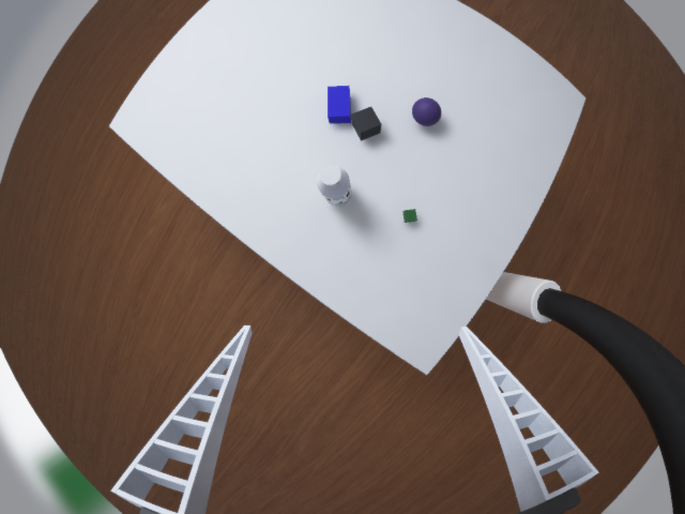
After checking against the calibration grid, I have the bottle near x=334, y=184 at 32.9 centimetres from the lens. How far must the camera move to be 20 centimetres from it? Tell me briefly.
It works out to 12.9 centimetres.

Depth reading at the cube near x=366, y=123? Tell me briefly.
The depth is 39.6 centimetres.

